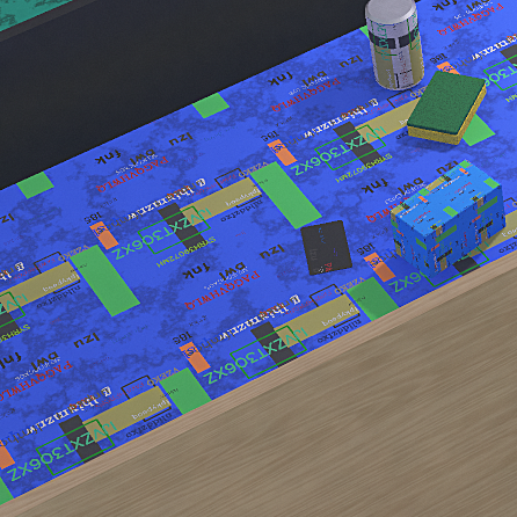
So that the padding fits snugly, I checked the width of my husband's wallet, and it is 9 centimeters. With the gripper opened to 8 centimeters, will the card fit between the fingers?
yes
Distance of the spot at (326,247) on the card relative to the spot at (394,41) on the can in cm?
31 centimeters
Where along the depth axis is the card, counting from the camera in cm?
317 centimeters
